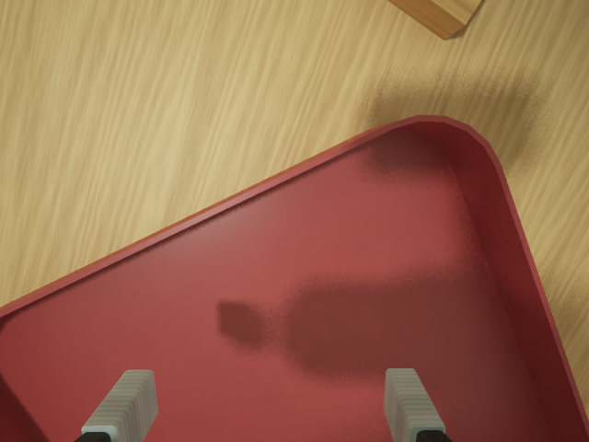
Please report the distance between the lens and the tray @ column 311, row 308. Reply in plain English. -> 0.175 metres or so.
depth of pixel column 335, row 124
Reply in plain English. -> The depth is 0.159 metres.
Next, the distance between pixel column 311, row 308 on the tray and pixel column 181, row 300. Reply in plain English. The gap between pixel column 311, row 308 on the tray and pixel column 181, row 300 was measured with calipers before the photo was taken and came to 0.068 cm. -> About 0.068 metres, going by the photo. Is 0.068 cm a typo?
